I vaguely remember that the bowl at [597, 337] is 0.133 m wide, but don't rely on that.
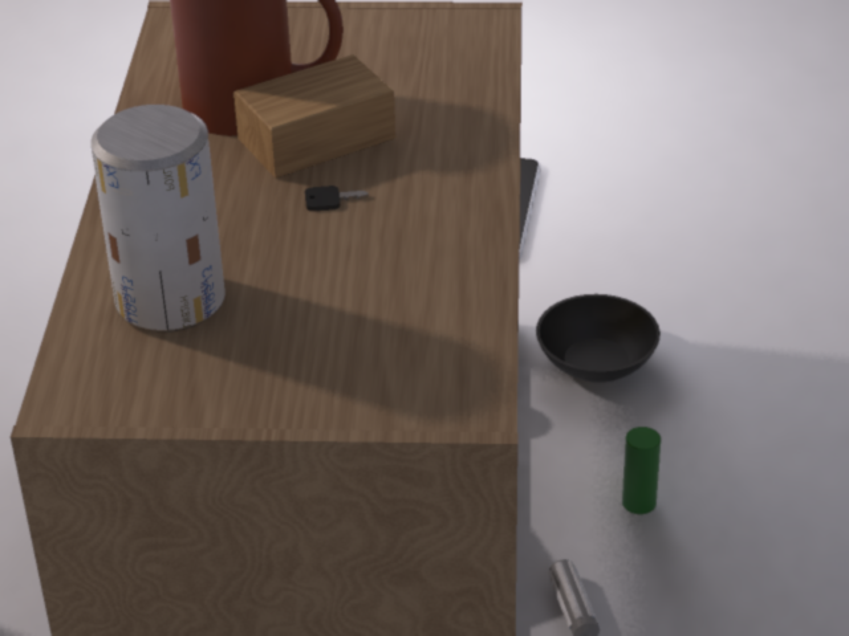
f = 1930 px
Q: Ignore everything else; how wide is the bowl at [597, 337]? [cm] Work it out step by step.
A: Depth ≈ 157.8 cm
Edges: (537, 338), (659, 338)
Size in pixels = 659 − 537 = 122 px
True size = depth × size in pixels ÷ focal length = 157.8 × 122 ÷ 1930 = 10.0 cm
